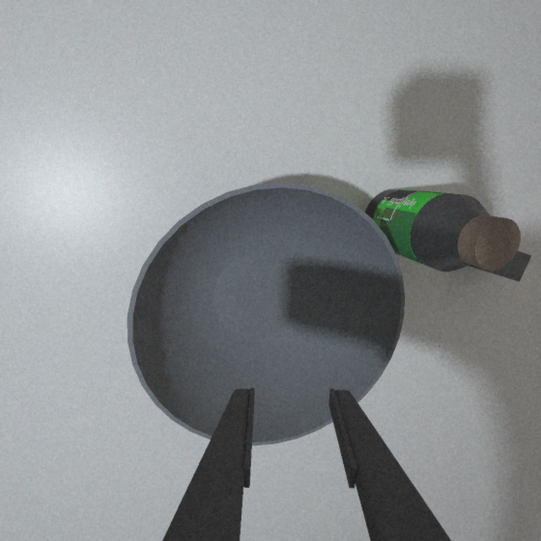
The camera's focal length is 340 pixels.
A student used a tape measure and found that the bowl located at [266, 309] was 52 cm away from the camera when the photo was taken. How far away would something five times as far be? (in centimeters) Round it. 260 cm.
